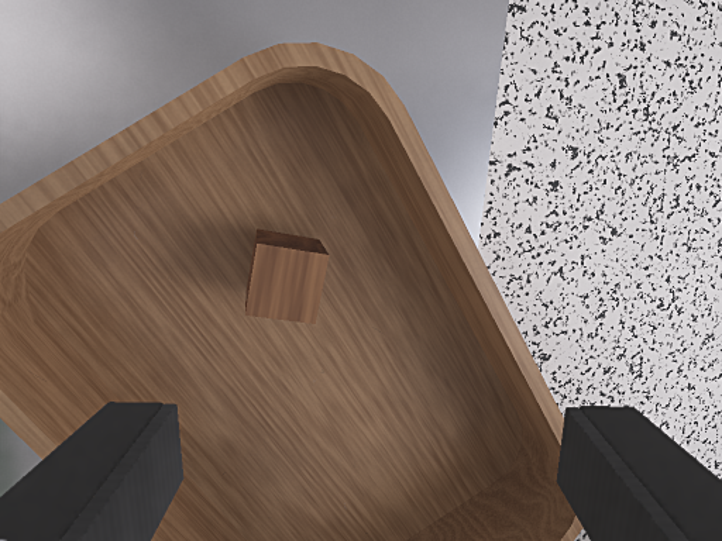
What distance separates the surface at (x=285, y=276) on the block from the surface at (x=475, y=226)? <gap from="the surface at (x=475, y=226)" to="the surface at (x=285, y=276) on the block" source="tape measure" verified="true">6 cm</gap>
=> The answer is 6 cm.
